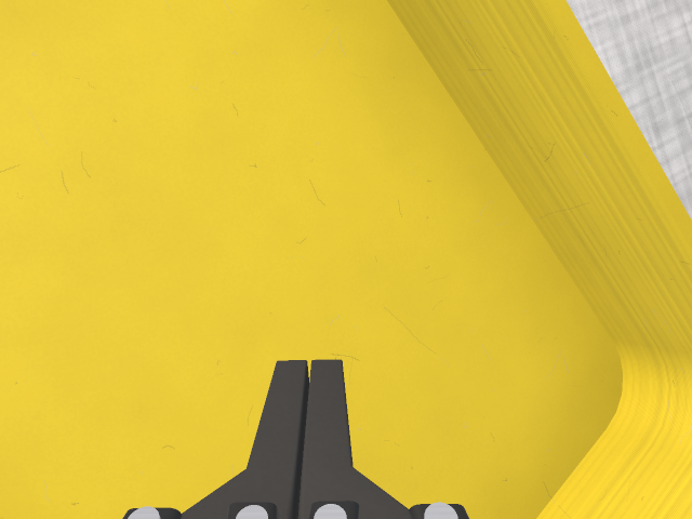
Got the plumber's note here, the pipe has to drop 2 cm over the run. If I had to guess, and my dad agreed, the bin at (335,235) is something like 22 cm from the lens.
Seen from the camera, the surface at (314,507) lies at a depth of 8 cm.
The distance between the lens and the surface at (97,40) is 14 cm.
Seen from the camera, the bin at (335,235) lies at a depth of 16 cm.
